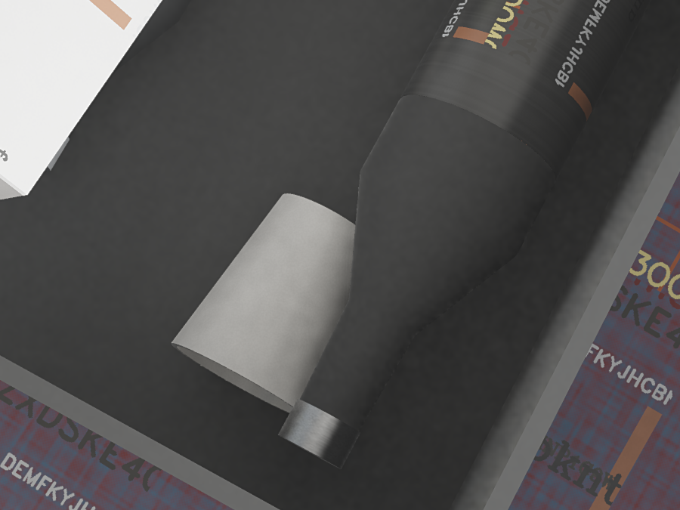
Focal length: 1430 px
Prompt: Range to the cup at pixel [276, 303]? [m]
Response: 0.608 meters

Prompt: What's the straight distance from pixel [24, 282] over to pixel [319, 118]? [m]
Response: 0.161 meters

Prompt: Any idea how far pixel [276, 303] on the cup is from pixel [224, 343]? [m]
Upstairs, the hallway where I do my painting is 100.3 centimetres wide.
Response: 0.028 meters

